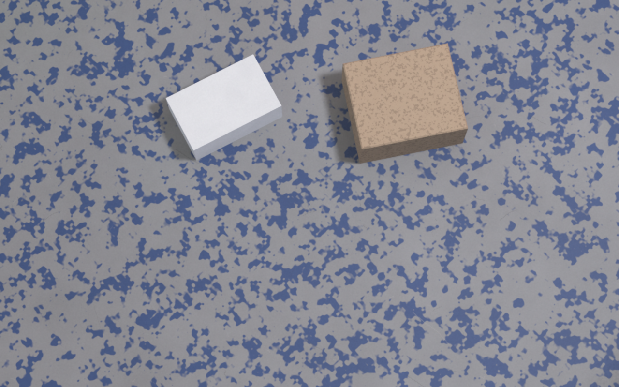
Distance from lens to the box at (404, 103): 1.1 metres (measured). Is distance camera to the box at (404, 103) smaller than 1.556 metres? Yes
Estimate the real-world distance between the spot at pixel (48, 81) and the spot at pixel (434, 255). 0.323 metres
